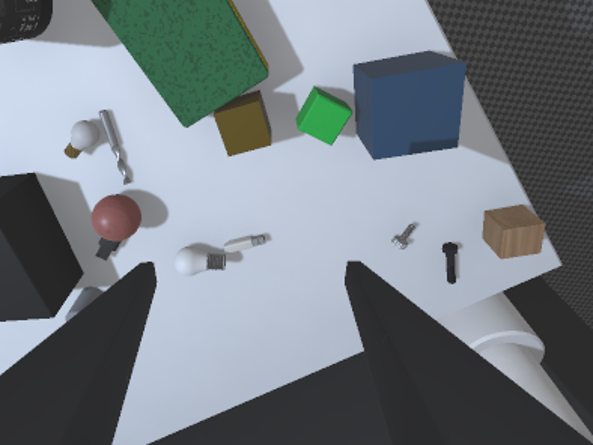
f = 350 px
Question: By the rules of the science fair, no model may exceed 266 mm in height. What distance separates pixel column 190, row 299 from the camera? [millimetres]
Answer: Roughly 391 mm.

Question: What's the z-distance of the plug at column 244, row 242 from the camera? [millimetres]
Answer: Roughly 339 mm.

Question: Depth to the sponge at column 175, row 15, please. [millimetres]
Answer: Roughly 204 mm.

